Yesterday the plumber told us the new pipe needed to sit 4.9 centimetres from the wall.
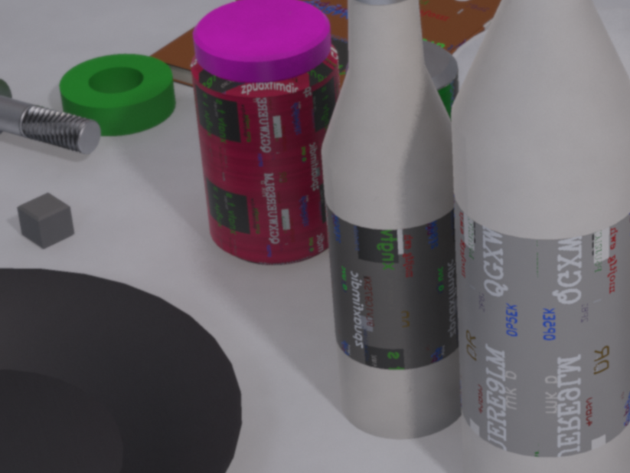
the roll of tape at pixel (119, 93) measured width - 6.4 centimetres
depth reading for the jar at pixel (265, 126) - 95.7 centimetres
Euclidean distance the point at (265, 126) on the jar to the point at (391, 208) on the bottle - 15.8 centimetres
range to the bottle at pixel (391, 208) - 82.2 centimetres
